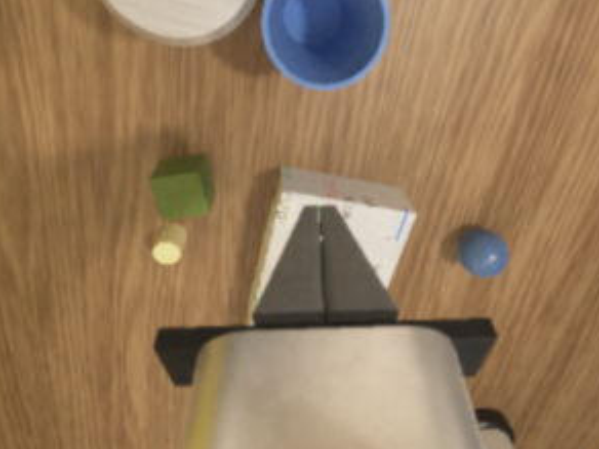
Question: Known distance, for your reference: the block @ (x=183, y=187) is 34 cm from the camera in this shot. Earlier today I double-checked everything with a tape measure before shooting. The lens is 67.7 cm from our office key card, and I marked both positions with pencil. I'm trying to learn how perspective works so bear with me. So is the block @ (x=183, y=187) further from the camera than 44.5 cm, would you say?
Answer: Nope.

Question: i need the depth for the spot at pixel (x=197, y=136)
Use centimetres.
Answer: 35.8 cm.

